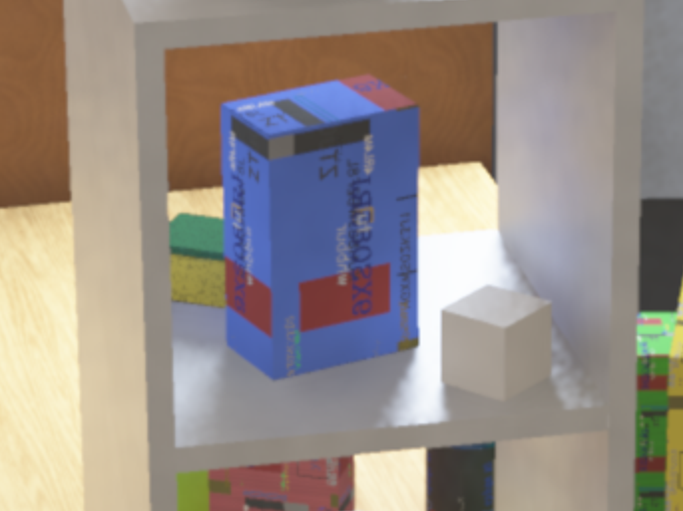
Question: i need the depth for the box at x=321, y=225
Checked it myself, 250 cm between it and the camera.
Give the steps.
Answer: Distance = 250.0 cm (given)
So the depth is 250.0 cm.
